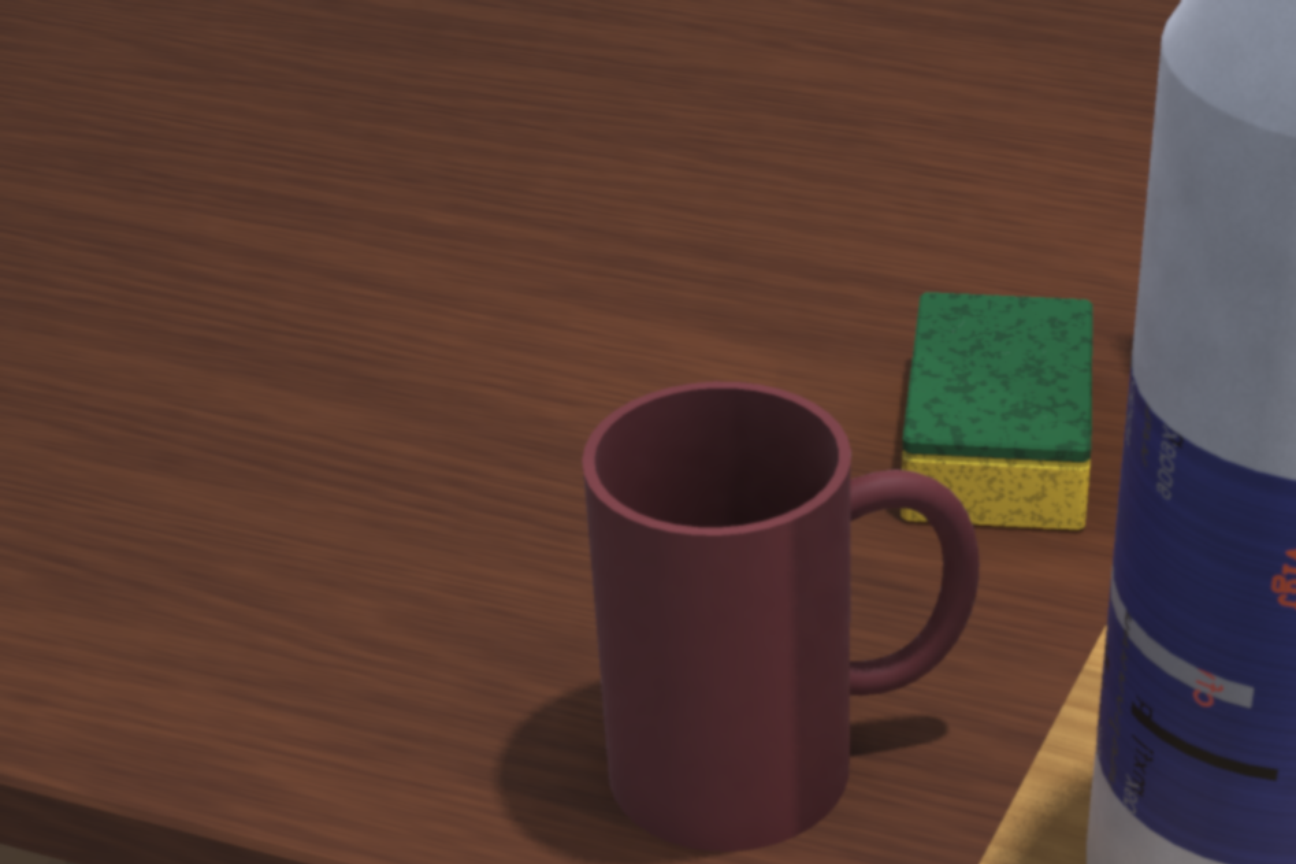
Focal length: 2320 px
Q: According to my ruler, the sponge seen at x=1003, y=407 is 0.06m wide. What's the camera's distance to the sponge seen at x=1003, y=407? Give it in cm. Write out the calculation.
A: Actual span ≈ 6.0 cm (from the question)
Endpoints: (906, 406), (1092, 415)
Apparent span = √((1092 - 906)² + (415 - 406)²) = 186 px
Distance from the camera = focal length × actual span / apparent span = 2320 × 6.0 / 186 = 74.8 cm
